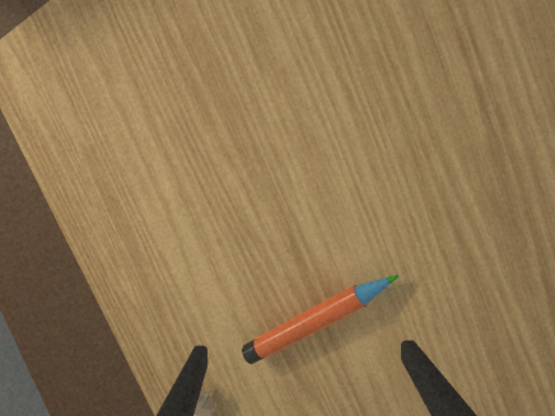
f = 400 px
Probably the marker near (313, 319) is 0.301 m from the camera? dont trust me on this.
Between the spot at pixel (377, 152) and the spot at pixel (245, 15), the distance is 0.118 m.
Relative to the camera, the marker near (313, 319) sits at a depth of 0.269 m.
